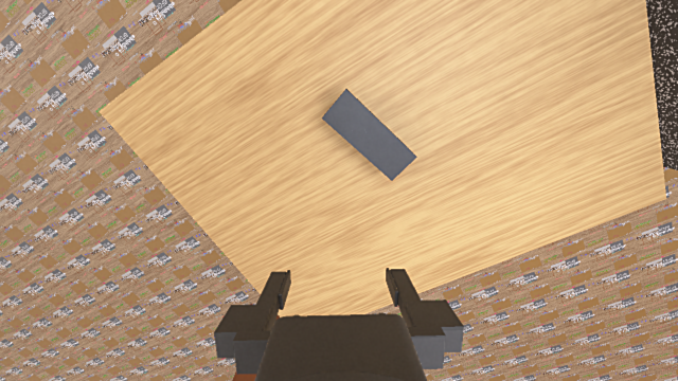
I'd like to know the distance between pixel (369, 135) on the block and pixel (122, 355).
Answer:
2.657 metres.
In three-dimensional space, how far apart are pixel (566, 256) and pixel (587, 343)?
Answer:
0.804 metres.
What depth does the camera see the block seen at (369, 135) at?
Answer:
0.396 metres.
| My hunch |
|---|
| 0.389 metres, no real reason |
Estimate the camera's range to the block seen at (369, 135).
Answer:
0.396 metres.
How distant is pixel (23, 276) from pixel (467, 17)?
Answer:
2.719 metres.
